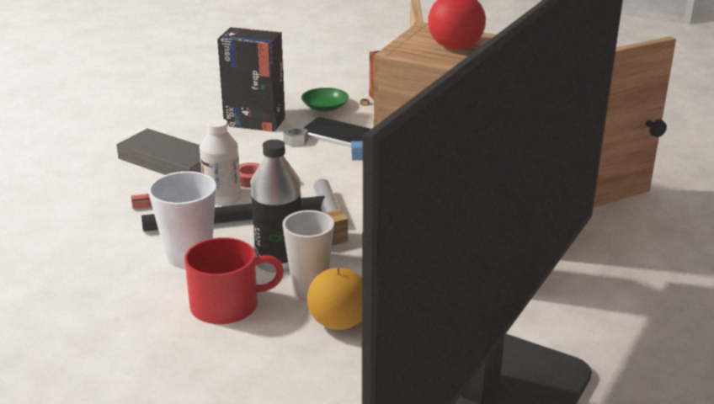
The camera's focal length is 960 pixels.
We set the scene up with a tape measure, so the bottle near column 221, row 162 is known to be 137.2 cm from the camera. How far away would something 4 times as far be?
548.8 cm

